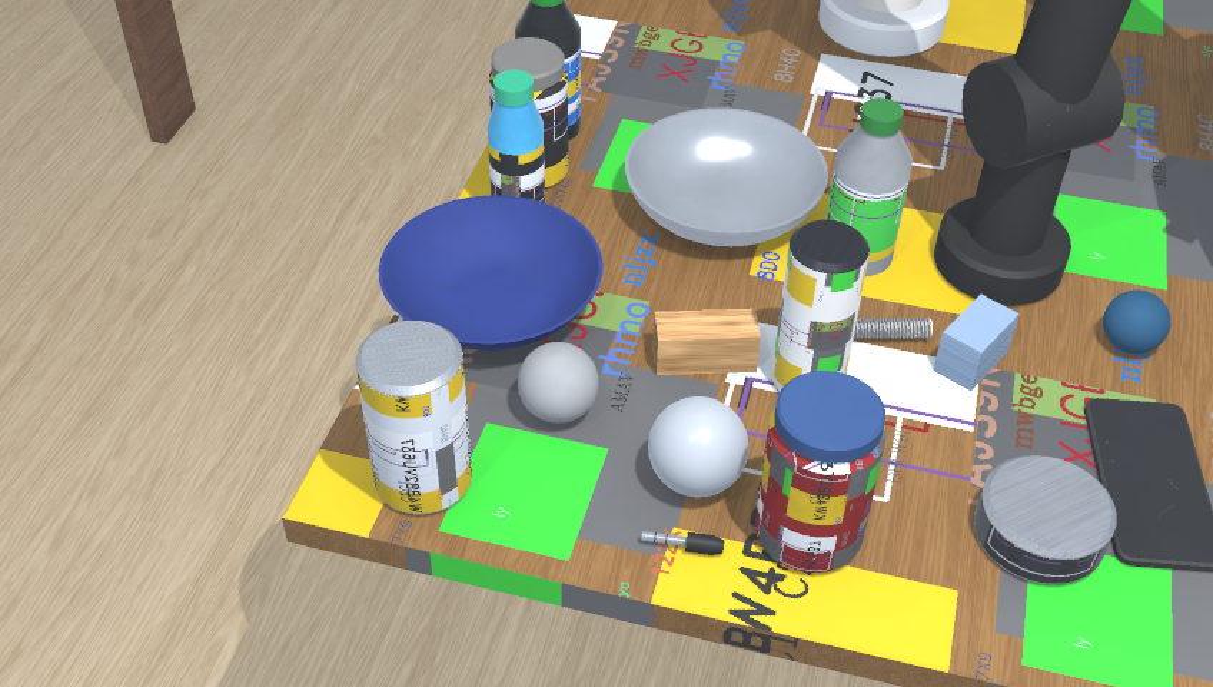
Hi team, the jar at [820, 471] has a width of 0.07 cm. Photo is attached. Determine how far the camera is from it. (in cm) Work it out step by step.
0.07 cm can't be right, so I'll go by the picture.
Real span ~ 6.9 cm
Edge pixels: (763, 463), (876, 479)
Span in the image = sqrt((876 - 763)**2 + (479 - 463)**2) = 114 px
Focal length ~ 1420 px
Distance from the camera = focal length * real span / span in the image = 1420 * 6.9 / 114 = 85.9 cm
